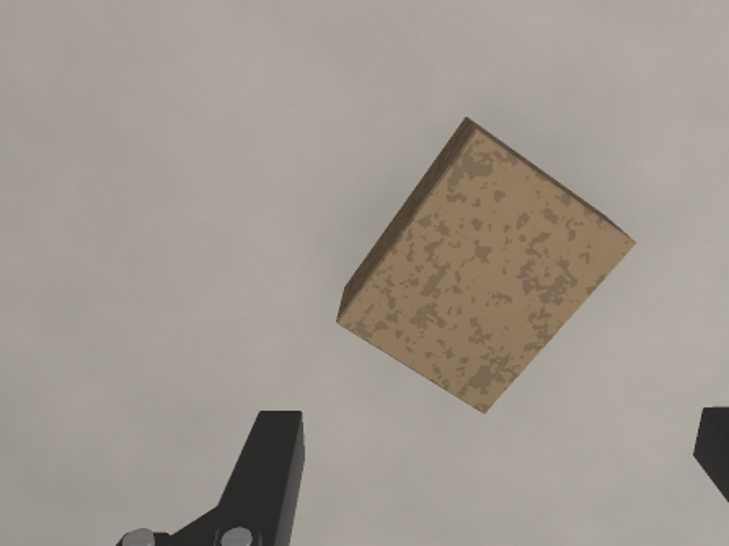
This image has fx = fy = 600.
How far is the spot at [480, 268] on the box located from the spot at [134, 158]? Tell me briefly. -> Around 132 millimeters, point to point.
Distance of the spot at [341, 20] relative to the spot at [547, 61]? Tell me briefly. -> Roughly 70 millimeters in a straight line.
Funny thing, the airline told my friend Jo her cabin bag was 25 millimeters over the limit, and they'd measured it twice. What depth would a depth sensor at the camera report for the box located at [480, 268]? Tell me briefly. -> The camera is 195 millimeters from the box located at [480, 268].
